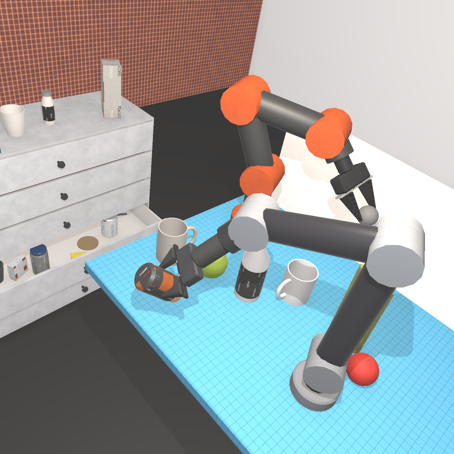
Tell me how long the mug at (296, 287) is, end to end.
11.9 centimeters
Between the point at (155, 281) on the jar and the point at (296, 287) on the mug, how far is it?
37.3 centimeters
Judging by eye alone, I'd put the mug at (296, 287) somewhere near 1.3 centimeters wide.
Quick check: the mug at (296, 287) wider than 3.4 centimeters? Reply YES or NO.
YES
